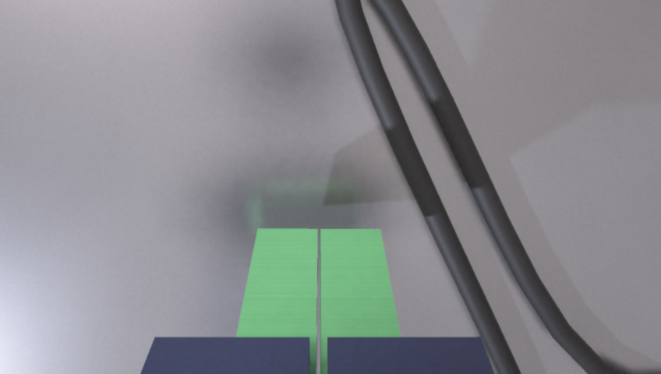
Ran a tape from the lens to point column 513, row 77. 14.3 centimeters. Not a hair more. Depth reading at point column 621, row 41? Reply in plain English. It's 14.3 centimeters away.
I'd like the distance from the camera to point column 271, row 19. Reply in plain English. The depth is 13.5 centimeters.
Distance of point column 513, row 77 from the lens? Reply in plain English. 14.3 centimeters from the camera.
